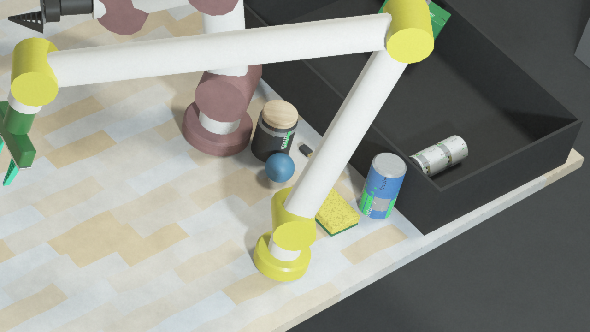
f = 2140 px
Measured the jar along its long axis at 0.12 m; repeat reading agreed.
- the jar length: 0.12 m
